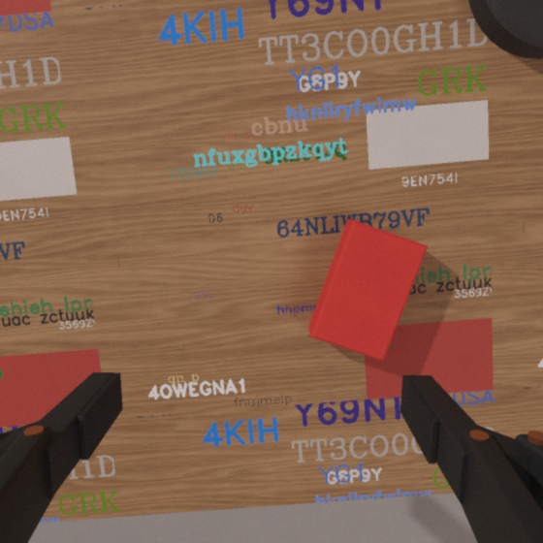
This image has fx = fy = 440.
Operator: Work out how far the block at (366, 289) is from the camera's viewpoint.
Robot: 10.2 in
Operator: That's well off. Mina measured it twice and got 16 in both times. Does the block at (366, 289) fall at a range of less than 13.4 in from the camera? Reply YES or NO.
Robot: NO
